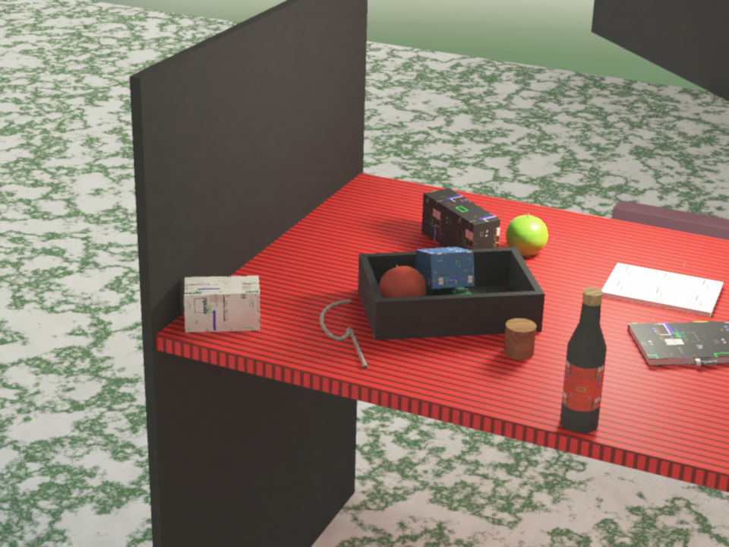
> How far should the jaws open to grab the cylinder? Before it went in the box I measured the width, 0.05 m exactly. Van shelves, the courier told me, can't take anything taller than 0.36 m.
It's 0.05 m, as stated.
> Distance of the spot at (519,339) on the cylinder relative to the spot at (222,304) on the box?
0.52 m
